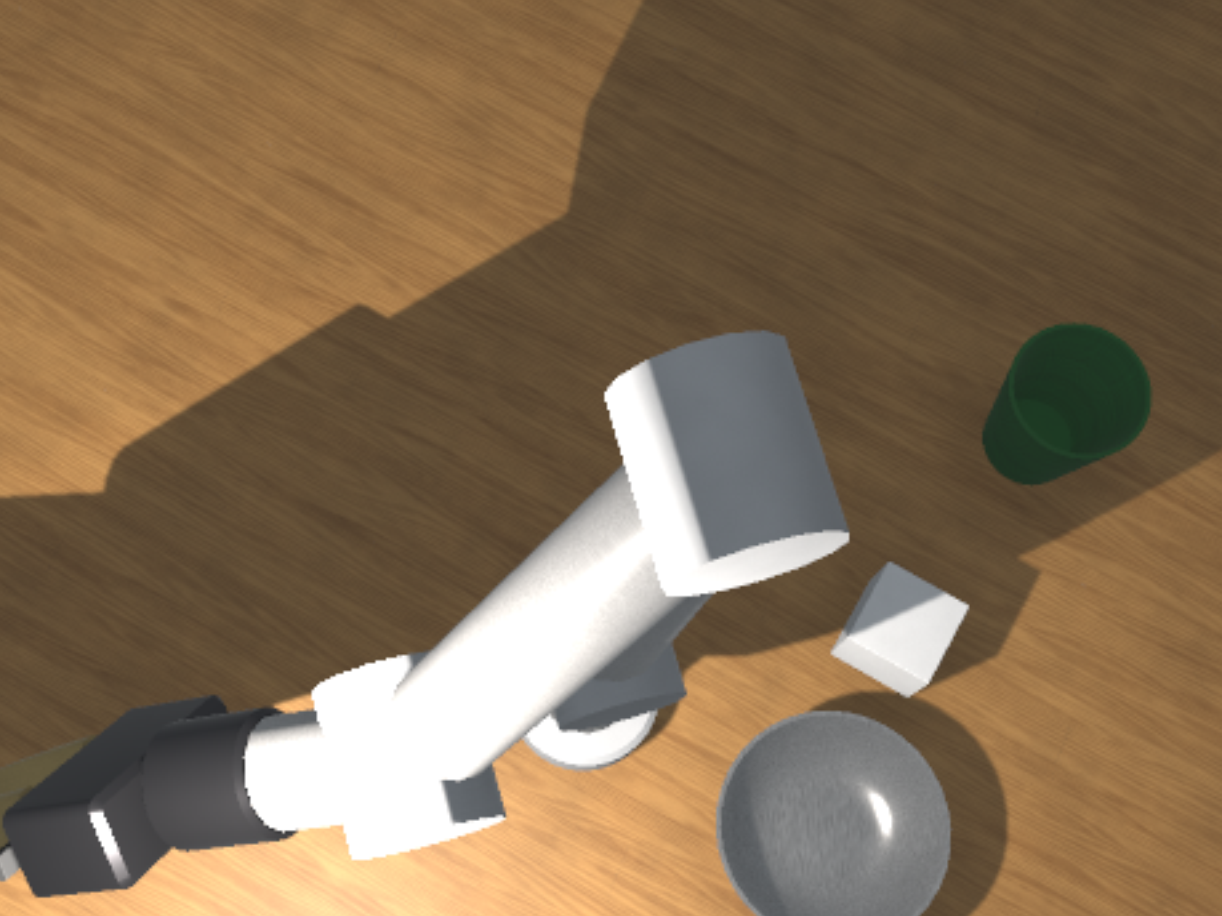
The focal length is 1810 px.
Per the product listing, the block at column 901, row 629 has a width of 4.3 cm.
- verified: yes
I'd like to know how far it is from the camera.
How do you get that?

Actual size = 4.3 cm (your figure)
Opposite edges: (858, 606), (944, 654)
Apparent size = √((944 - 858)² + (654 - 606)²) = 98 px
Depth = focal length × actual size / apparent size = 1810 × 4.3 / 98 = 79.4 cm
